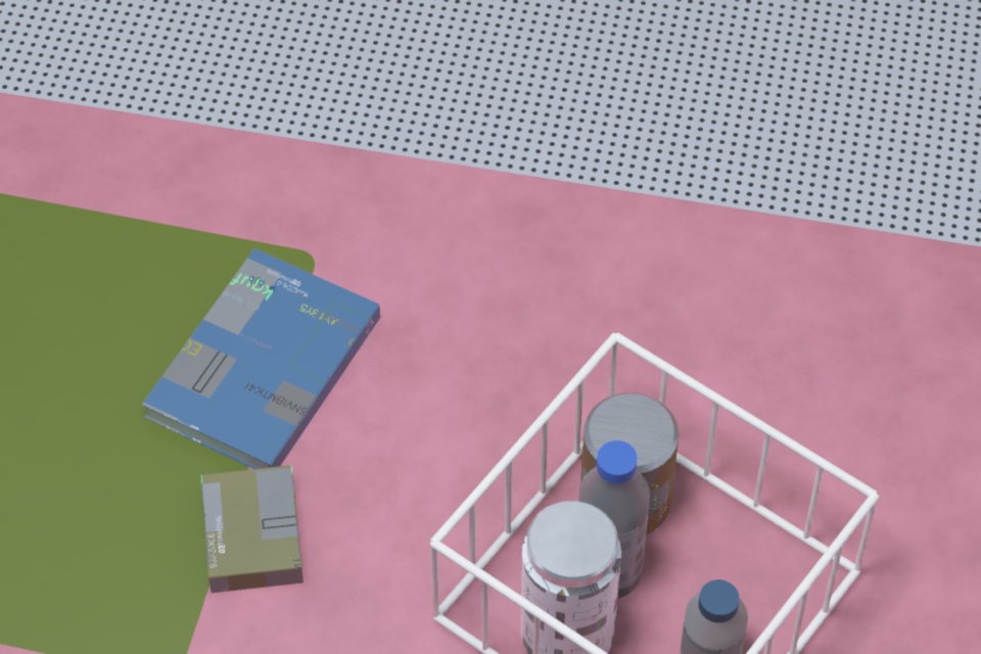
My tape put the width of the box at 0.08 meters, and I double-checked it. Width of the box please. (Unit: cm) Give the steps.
True size ≈ 8.0 cm (your figure)
There's nothing to calculate: the width is 8.0 cm.
